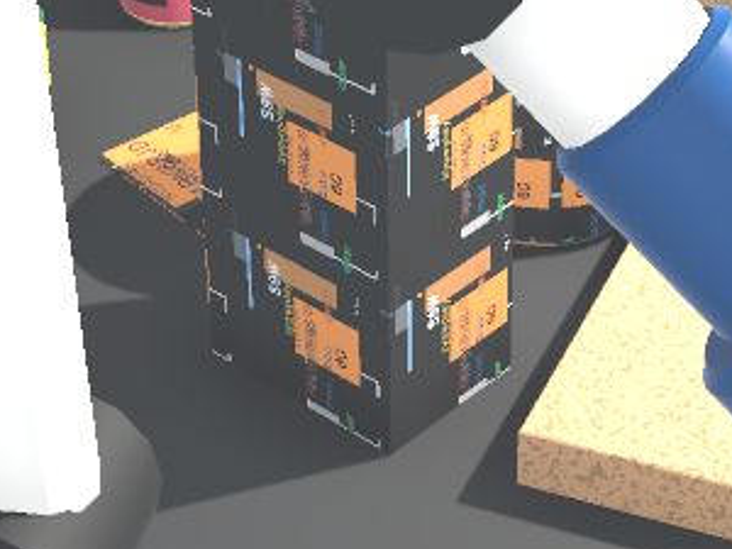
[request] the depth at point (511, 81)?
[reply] 64 centimetres.
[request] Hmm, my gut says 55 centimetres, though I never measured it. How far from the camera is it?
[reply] 64 centimetres.
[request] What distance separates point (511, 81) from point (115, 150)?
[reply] 52 centimetres.
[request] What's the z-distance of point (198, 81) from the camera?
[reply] 95 centimetres.
